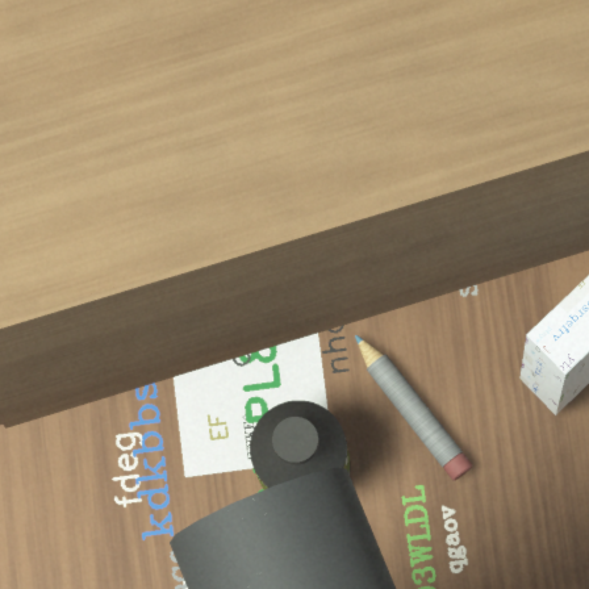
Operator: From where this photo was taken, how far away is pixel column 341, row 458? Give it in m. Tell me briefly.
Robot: It's about 2.11 m away.
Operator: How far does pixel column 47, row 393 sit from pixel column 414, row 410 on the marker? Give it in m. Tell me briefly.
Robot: Straight line: 0.25 m.
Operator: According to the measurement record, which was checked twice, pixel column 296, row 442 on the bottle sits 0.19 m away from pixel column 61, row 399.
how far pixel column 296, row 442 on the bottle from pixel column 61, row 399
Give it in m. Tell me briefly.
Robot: No need to estimate: it's 0.19 m.
